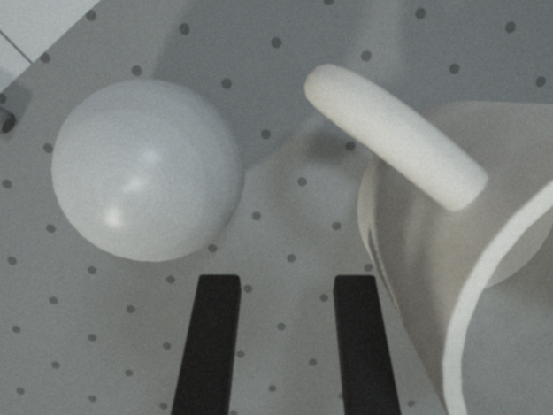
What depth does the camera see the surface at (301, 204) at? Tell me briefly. Maybe 0.153m.
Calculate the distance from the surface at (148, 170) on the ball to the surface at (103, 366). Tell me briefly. approx 0.12m
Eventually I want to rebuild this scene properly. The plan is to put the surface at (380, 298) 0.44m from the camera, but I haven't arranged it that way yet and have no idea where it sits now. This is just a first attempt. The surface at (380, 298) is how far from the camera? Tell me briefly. Roughly 0.163m.
